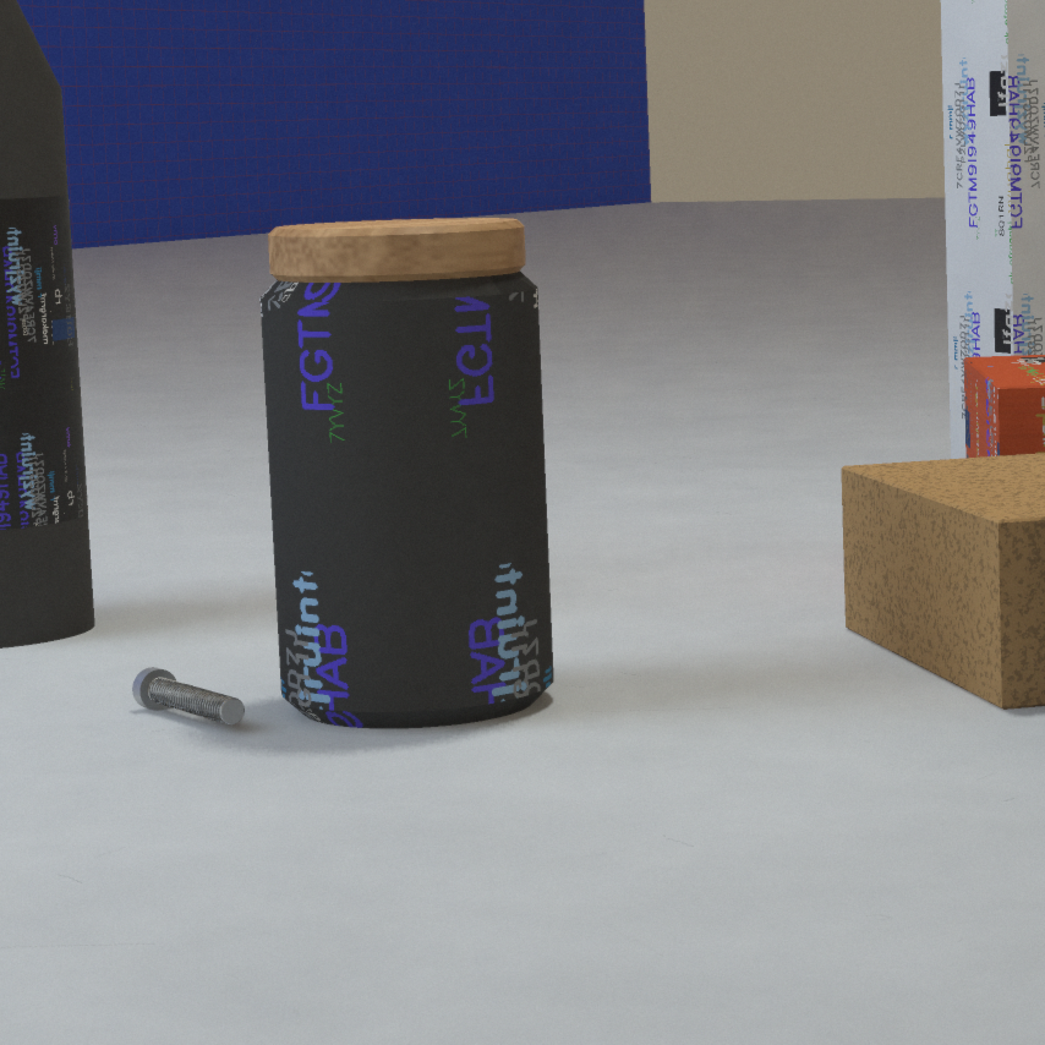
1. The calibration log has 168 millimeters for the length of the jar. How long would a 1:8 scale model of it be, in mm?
21 millimeters
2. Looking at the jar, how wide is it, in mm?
92 millimeters
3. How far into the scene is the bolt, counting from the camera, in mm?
1016 millimeters
